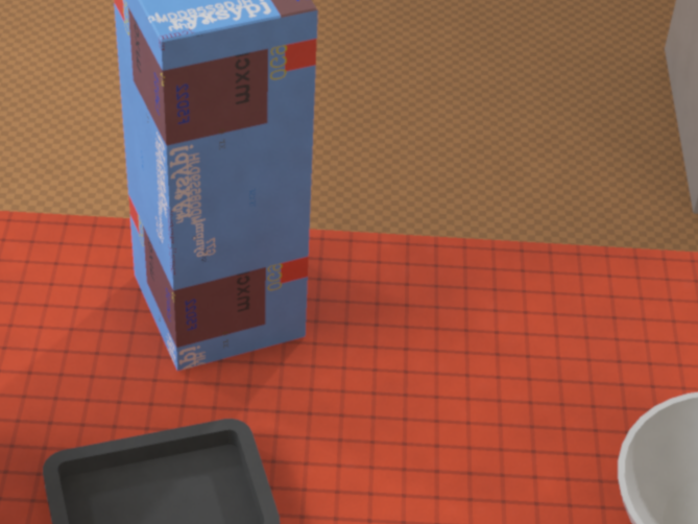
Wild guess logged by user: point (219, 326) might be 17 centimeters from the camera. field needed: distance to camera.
77 centimeters
